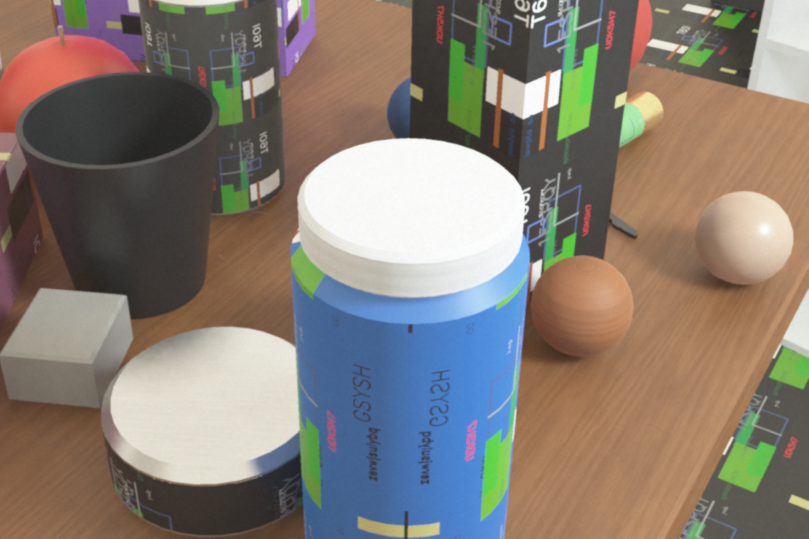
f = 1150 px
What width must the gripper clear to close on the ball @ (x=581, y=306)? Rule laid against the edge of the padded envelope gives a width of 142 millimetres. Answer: Just about 42 millimetres.
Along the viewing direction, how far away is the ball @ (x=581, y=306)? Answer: I'd estimate 471 millimetres.
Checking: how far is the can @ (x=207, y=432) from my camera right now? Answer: Its depth is about 413 millimetres.
